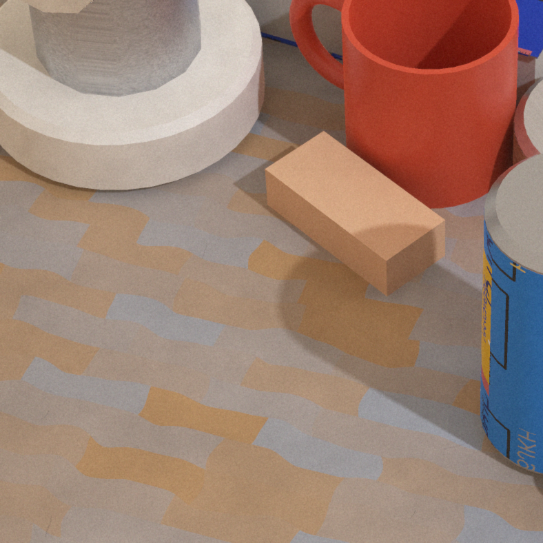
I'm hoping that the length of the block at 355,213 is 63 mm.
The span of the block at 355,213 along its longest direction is 80 mm.
